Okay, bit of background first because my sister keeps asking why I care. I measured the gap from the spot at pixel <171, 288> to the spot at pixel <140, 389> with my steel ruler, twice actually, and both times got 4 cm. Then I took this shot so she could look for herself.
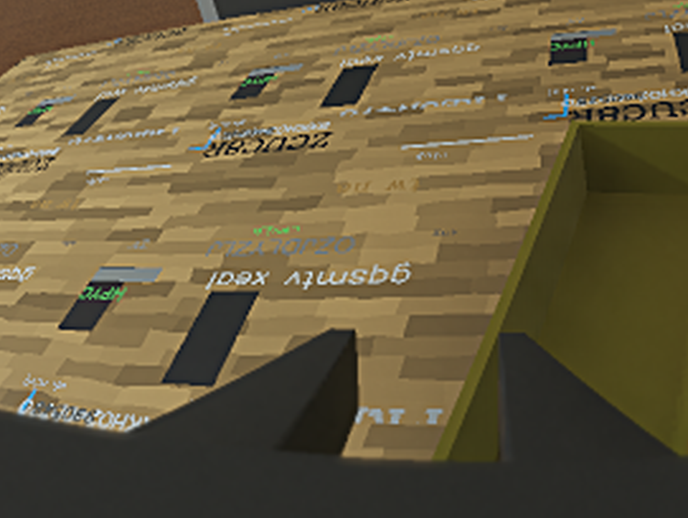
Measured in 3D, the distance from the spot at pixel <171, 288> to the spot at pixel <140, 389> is 4 cm.
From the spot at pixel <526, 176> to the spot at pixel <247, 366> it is 9.7 cm.
